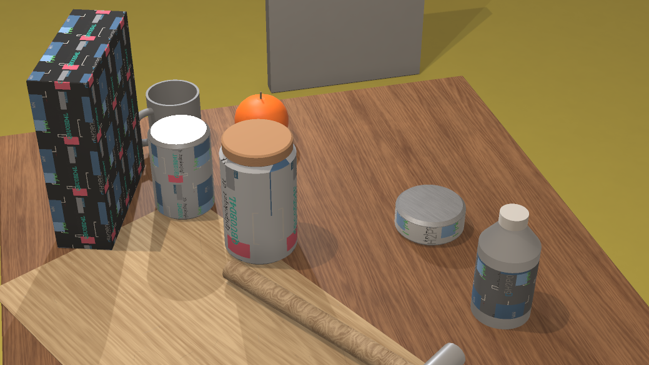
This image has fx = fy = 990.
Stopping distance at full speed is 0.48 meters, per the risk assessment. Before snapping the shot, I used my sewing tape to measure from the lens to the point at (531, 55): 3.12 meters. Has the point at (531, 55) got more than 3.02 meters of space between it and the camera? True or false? True.
